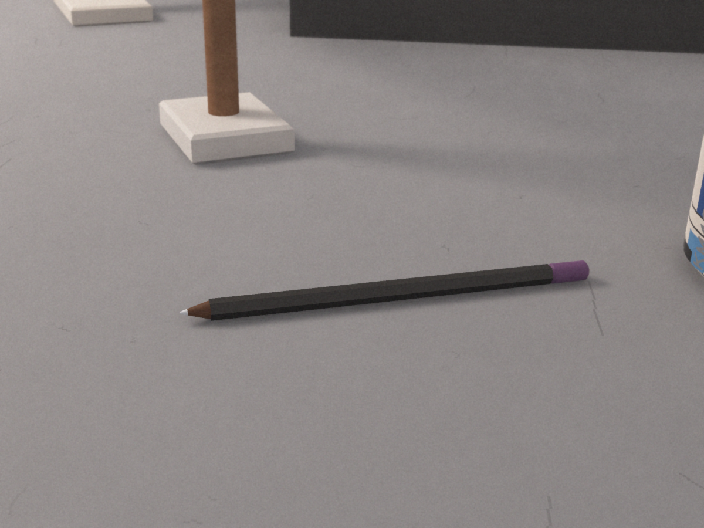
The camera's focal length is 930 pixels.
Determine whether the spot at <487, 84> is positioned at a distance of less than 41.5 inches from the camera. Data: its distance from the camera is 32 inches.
yes
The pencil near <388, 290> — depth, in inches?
17.1 inches
